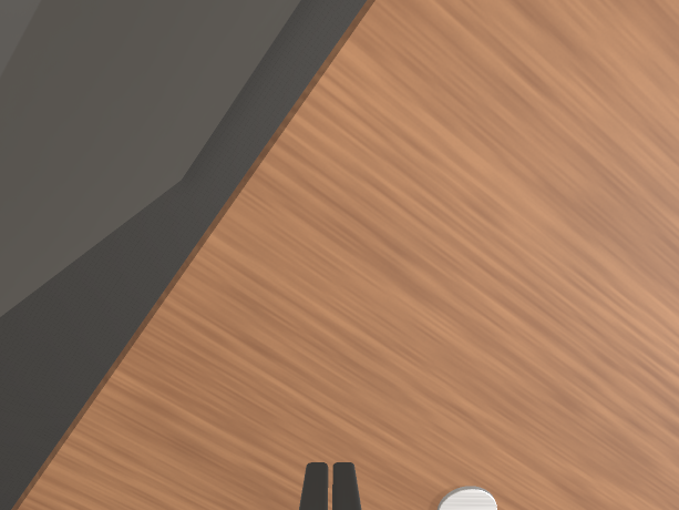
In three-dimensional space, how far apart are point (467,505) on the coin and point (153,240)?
97.8 cm.

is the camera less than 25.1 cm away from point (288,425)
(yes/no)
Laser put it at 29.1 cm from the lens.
No.

